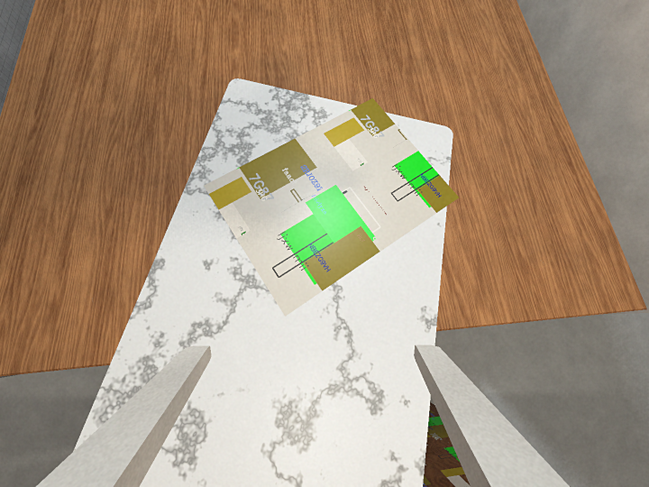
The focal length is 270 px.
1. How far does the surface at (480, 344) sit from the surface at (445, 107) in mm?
1154
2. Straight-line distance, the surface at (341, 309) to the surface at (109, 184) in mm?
350
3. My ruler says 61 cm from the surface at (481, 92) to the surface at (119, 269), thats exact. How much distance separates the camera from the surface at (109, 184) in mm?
366
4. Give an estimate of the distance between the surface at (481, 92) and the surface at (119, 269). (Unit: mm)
610
